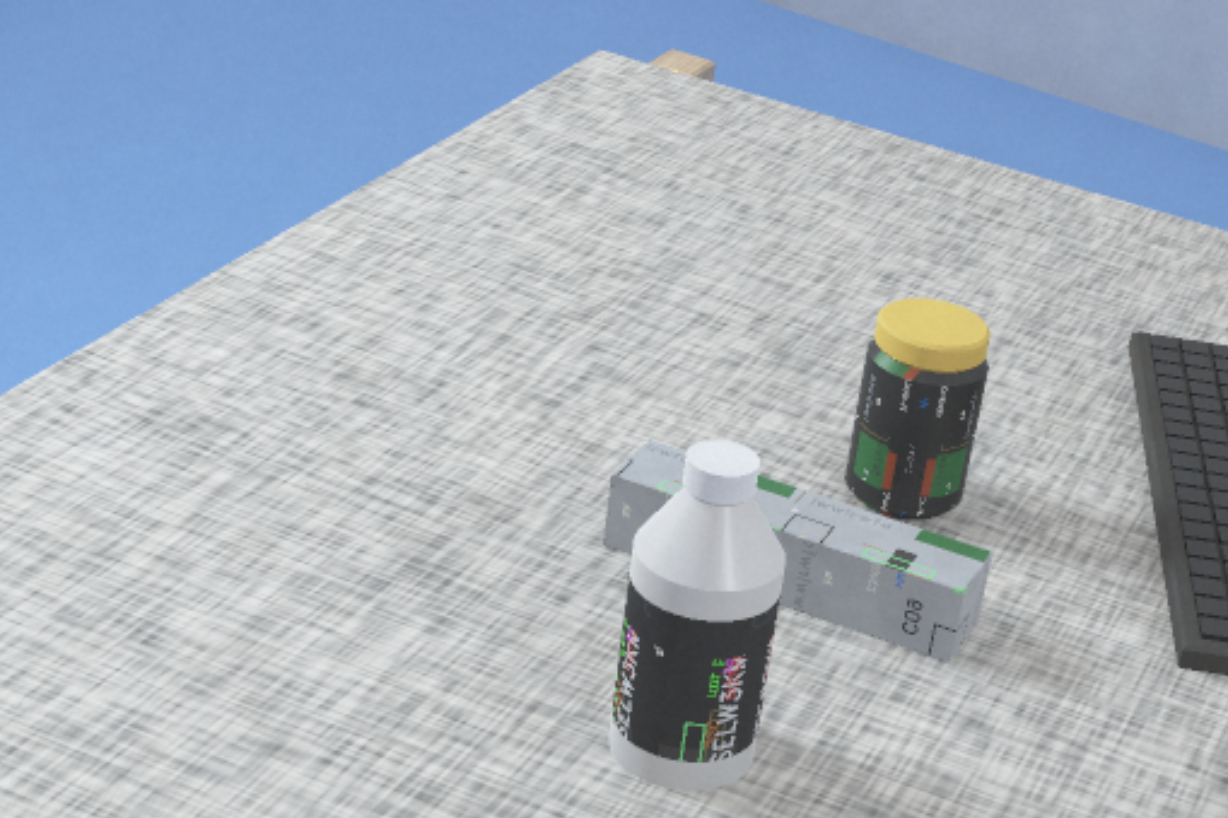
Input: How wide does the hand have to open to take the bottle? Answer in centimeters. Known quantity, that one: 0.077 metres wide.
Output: 7.7 cm
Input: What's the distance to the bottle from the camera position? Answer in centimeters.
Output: 122.2 cm
